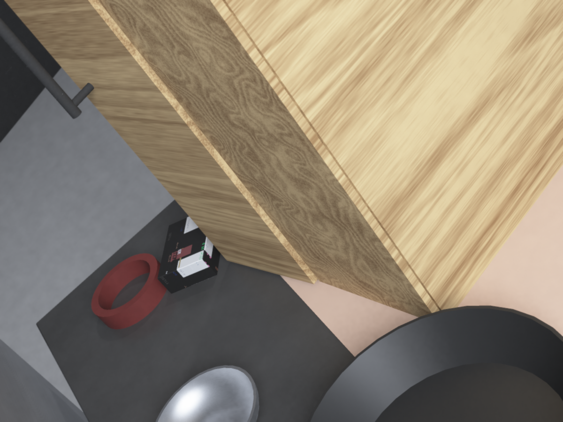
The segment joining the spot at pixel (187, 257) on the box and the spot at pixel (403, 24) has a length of 44.2 centimeters.
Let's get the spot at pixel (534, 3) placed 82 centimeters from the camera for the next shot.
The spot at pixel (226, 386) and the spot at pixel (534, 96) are 39.5 centimeters apart.
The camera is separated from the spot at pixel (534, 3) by 83.4 centimeters.
